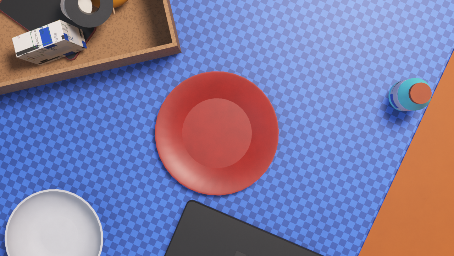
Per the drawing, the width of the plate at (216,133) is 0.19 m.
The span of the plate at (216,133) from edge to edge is 0.19 m.
